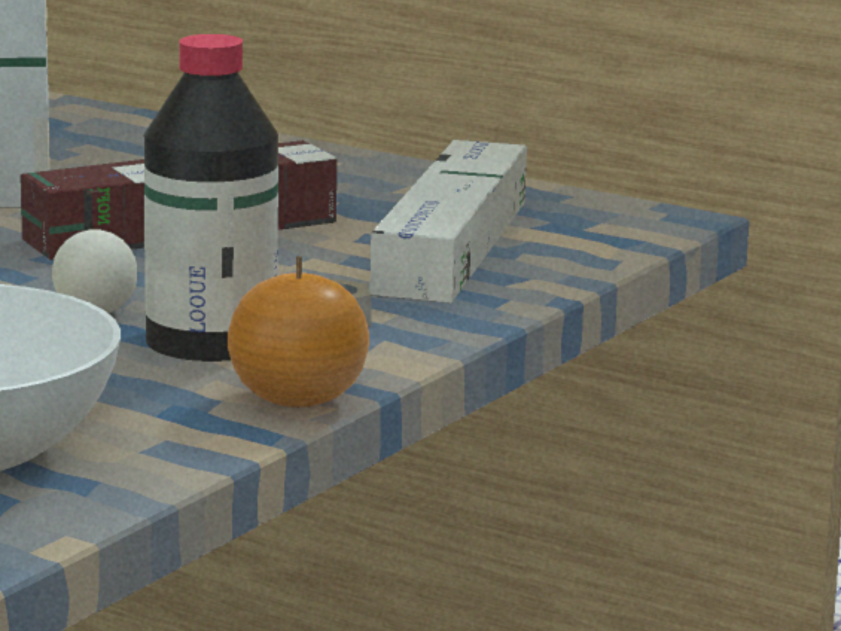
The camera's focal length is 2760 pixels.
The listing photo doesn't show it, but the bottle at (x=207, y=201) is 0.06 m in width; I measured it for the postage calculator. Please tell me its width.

0.06 m.

